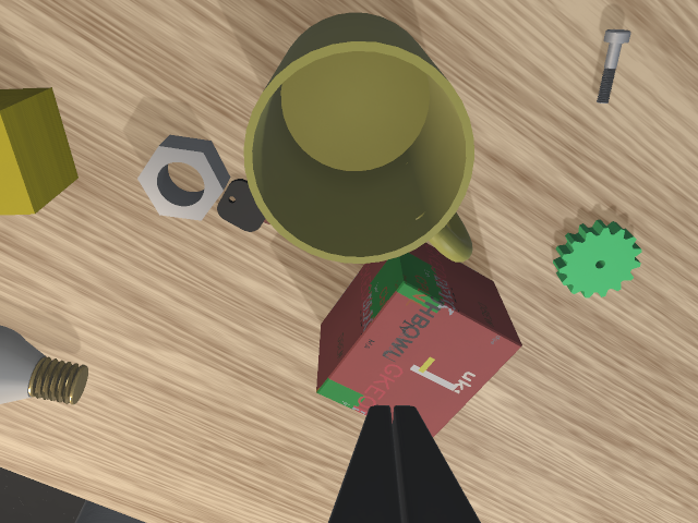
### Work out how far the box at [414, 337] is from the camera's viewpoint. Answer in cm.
~28 cm.

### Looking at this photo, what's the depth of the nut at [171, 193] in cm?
~30 cm.

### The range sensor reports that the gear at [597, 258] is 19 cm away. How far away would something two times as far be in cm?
38 cm.

